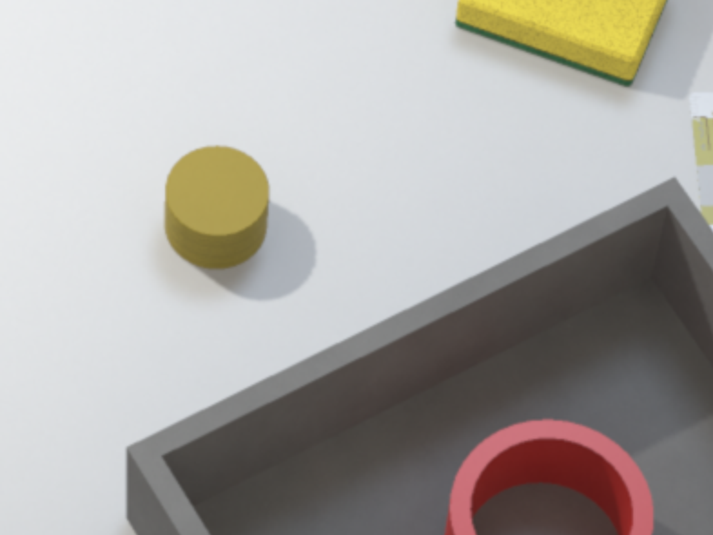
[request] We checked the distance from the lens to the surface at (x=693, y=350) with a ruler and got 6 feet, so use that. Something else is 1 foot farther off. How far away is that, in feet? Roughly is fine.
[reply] 7
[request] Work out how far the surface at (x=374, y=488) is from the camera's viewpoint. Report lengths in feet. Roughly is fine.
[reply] 6
